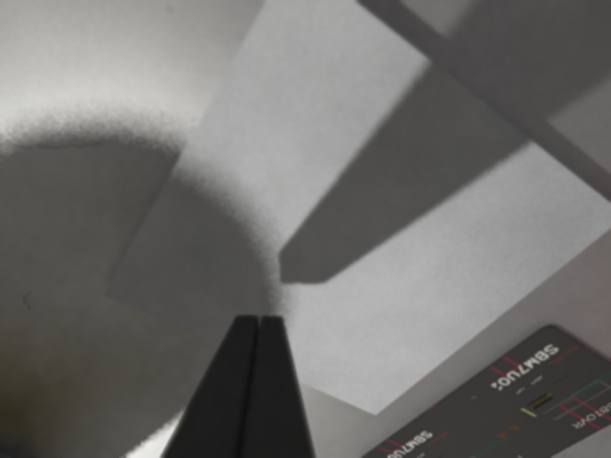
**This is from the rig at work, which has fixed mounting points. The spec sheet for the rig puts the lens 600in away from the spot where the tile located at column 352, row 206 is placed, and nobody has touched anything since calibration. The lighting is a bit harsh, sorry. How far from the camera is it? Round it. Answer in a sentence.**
About 4in, going by the photo. Is 600in a typo?

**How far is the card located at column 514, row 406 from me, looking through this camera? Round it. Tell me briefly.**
5in, roughly.

